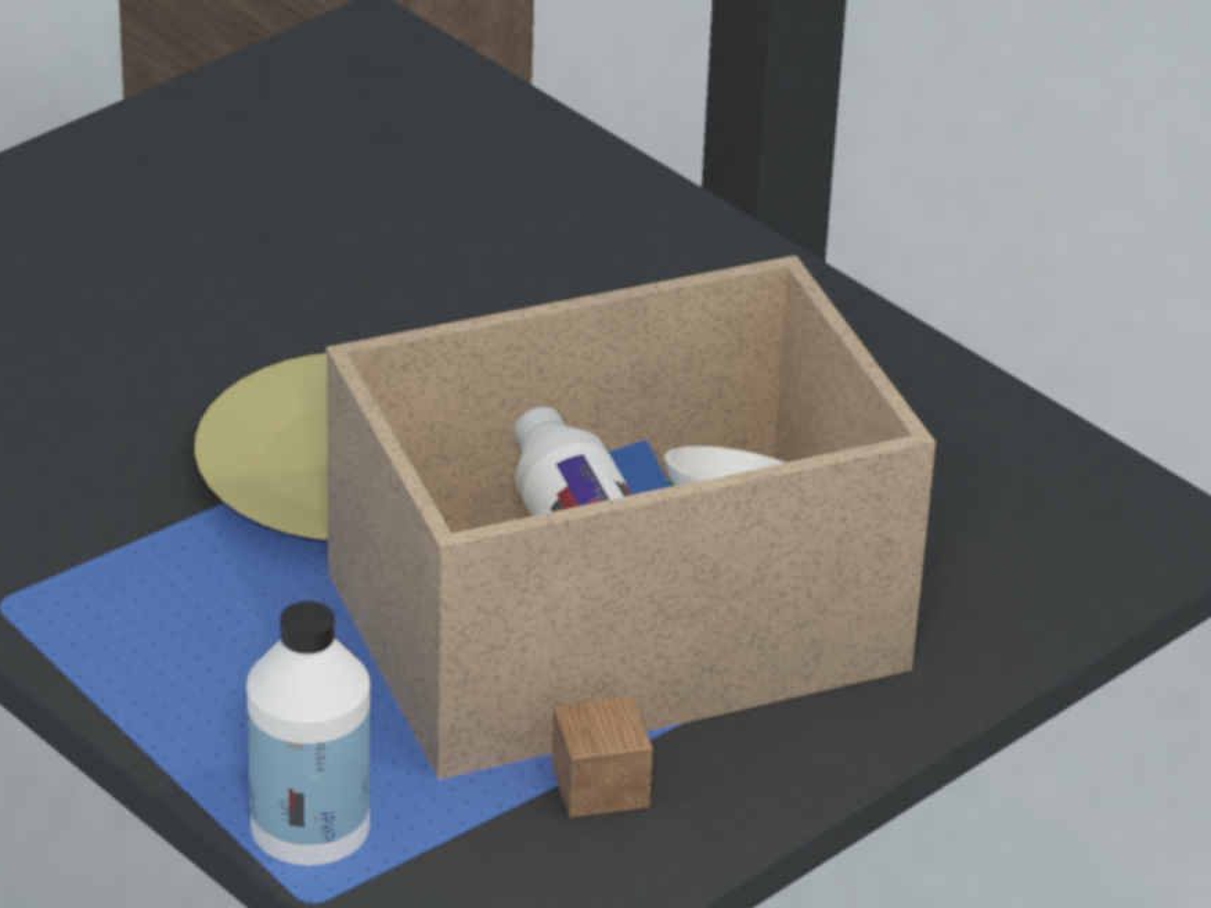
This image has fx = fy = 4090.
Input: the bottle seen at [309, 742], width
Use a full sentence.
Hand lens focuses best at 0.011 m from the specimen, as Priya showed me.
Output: The width of the bottle seen at [309, 742] is 0.07 m.
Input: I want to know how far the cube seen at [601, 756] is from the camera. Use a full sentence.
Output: In camera coordinates, the cube seen at [601, 756] has a depth of 2.3 m.
